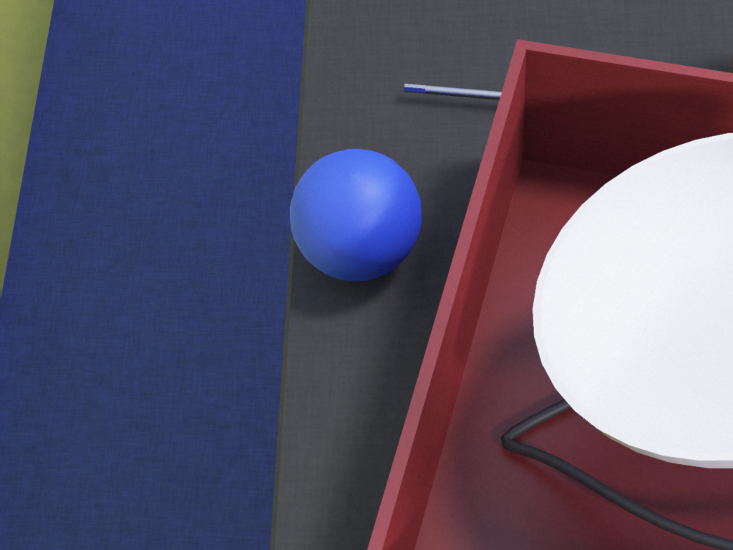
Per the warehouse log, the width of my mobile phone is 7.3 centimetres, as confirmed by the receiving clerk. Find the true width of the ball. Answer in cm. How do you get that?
Distance from the camera ≈ 79.2 cm
Edges: (290, 215), (421, 215)
Size in pixels = 421 - 290 = 131 px
Focal length ≈ 1870 px
True size = distance from the camera × size in pixels / focal length = 79.2 × 131 / 1870 = 5.5 cm
